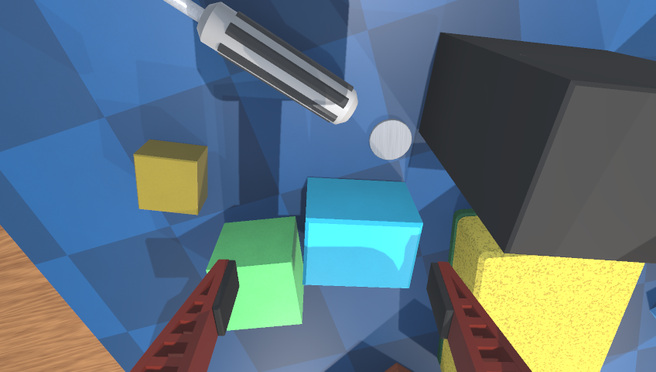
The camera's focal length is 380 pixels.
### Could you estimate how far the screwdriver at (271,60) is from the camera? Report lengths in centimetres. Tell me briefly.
About 14.1 centimeters from the camera.

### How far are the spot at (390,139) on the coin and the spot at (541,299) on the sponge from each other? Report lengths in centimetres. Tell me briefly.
Looks like 9.9 centimeters.

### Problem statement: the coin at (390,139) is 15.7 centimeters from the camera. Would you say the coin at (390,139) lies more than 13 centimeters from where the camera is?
yes

